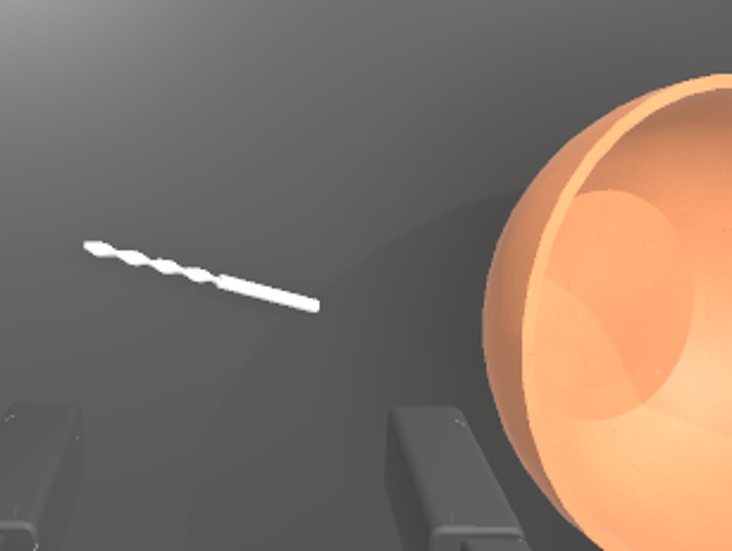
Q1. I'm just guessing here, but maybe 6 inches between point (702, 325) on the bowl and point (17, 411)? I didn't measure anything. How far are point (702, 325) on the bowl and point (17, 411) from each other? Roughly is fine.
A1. 8 inches

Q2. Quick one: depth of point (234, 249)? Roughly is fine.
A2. 8 inches

